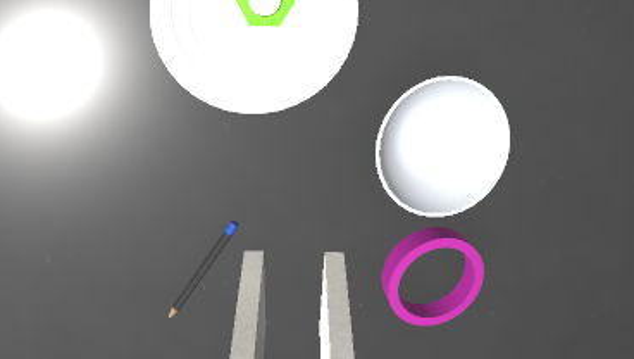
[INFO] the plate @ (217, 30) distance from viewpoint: 37 cm
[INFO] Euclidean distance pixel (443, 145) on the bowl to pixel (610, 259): 27.1 cm
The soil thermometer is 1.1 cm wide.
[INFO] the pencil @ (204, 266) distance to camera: 43.3 cm
